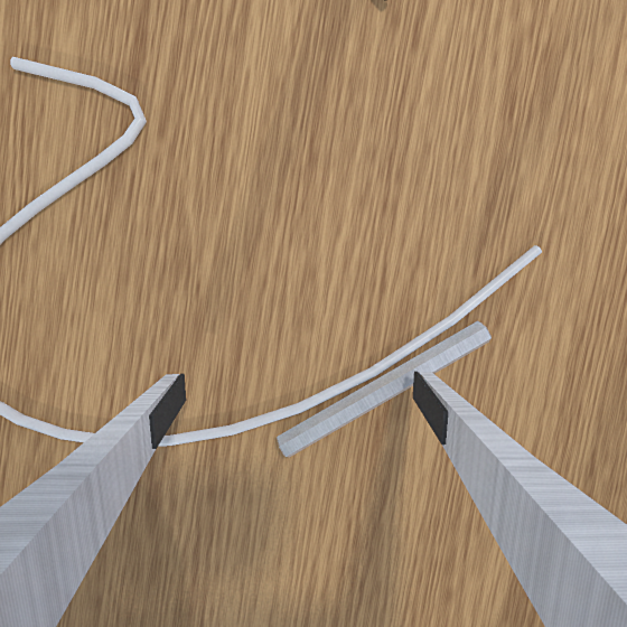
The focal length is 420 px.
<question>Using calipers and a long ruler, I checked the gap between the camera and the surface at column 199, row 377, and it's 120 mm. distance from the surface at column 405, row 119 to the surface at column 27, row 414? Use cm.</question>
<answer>13.5 cm.</answer>
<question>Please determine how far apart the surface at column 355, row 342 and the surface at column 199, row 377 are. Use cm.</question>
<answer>4.6 cm.</answer>
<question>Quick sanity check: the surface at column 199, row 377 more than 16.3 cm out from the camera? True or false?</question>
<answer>False.</answer>
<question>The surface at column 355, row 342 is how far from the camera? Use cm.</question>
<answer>12.2 cm.</answer>
